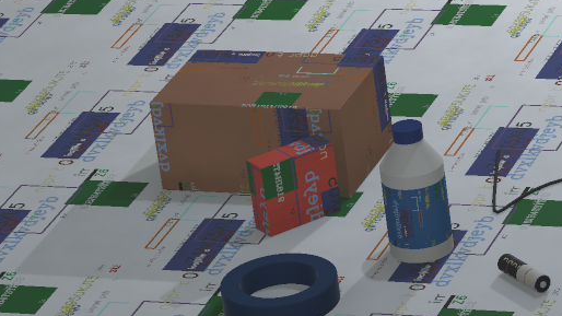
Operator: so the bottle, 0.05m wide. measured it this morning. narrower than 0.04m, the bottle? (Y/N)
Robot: N
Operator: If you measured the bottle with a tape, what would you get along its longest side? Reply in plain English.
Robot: The span of the bottle along its longest direction is 0.11m.
